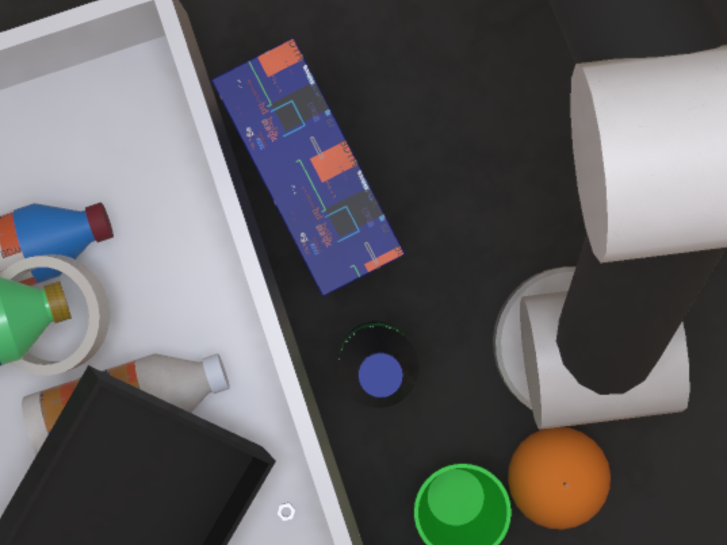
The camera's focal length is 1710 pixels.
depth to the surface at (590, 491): 1.333 m
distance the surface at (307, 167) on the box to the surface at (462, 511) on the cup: 0.372 m
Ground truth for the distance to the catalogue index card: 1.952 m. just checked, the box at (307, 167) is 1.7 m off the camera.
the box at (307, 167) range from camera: 1.7 m
